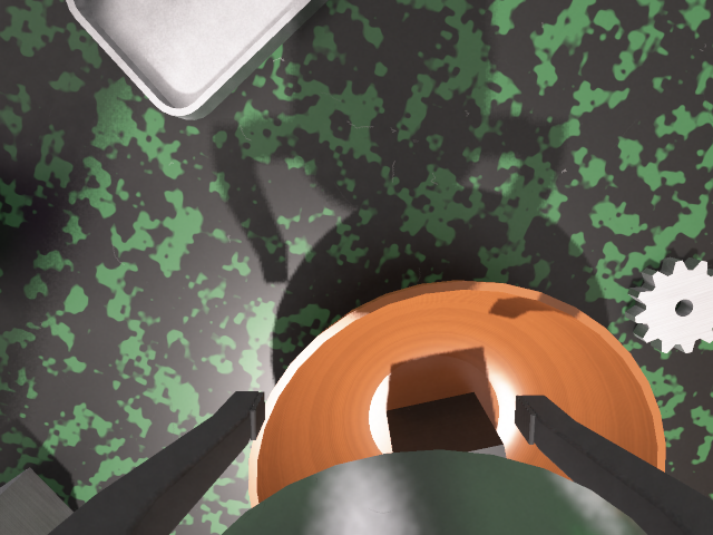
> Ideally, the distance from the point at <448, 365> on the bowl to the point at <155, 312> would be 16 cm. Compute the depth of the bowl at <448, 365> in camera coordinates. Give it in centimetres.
21.2 cm
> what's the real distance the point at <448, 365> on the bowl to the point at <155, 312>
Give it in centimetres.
13.4 cm
